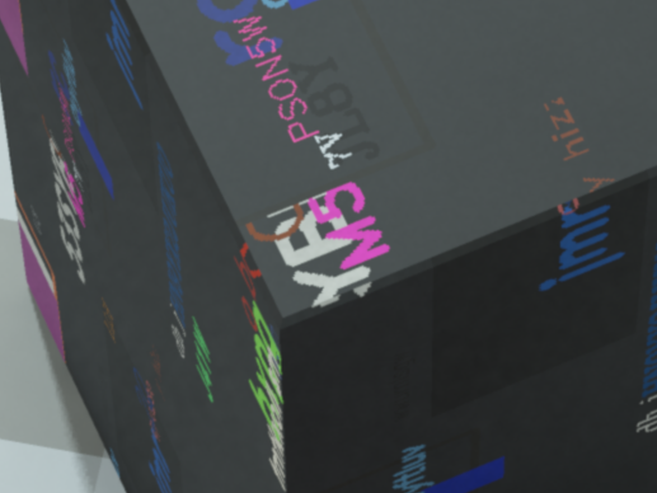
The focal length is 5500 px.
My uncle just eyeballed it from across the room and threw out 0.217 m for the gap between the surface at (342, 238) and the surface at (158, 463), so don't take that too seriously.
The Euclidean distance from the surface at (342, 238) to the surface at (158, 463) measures 0.134 m.
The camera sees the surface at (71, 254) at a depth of 0.719 m.
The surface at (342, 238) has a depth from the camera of 0.59 m.
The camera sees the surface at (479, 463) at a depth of 0.641 m.
